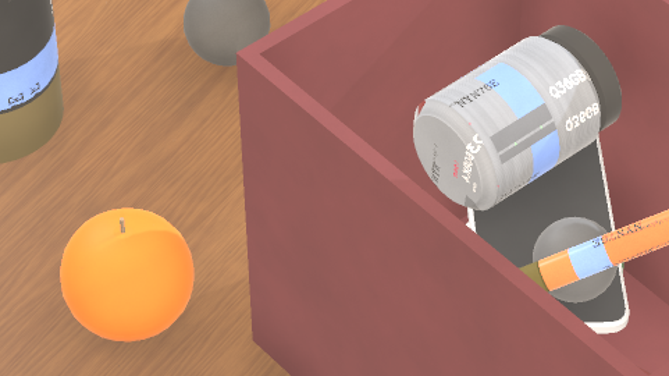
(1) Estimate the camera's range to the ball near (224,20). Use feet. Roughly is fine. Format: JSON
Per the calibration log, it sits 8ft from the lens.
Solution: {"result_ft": 8}
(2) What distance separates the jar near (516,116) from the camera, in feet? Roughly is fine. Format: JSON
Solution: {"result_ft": 7}
